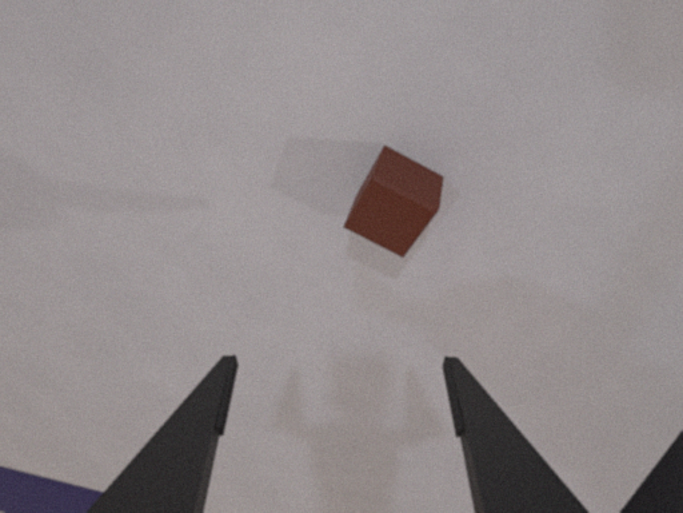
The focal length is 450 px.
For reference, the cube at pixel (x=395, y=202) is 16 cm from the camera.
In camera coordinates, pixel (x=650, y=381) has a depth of 22 cm.
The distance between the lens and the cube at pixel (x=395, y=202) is 16 cm.
